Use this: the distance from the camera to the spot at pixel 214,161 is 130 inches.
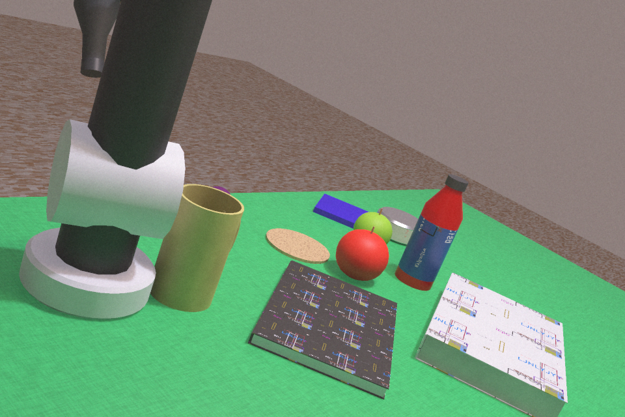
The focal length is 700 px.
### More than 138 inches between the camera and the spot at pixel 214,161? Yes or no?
no

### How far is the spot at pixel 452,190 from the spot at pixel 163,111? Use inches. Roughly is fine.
17

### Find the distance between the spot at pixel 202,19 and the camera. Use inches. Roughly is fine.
21

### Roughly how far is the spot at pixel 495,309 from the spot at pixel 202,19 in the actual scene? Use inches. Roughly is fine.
20

